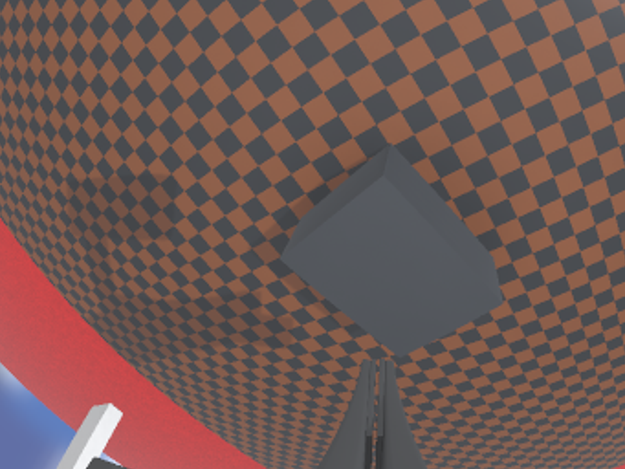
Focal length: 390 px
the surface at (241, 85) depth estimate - 15 cm
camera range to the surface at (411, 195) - 13 cm
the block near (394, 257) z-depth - 14 cm
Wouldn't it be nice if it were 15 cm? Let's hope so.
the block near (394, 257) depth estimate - 14 cm
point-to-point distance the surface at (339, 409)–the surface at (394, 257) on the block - 17 cm
